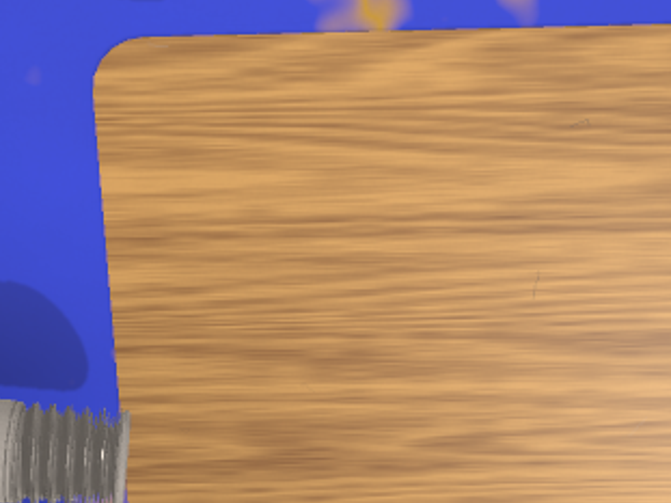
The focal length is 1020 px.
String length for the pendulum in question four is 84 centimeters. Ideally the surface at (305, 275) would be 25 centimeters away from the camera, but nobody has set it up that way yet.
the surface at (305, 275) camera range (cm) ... 19
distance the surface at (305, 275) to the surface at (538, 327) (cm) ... 5
